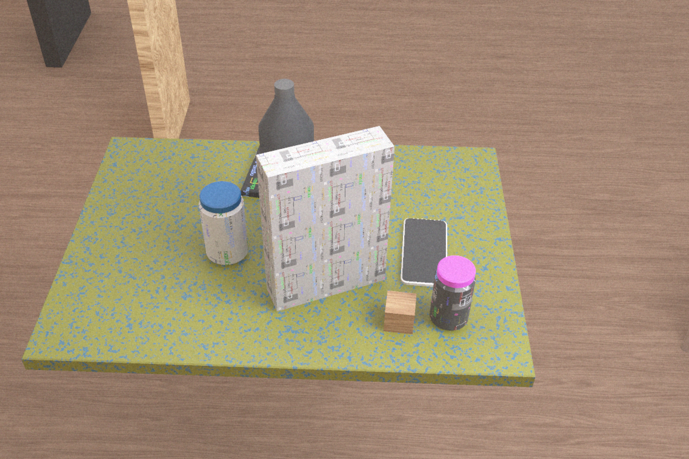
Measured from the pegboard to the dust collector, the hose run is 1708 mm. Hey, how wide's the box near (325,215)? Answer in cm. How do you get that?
Distance from the camera ≈ 118.5 cm
Edges: (262, 224), (389, 213)
Apparent size = sqrt((389 - 262)^2 + (224 - 213)^2) = 127 px
Focal length ≈ 780 px
Physical size = distance from the camera * apparent size / focal length = 118.5 * 127 / 780 = 19.3 cm
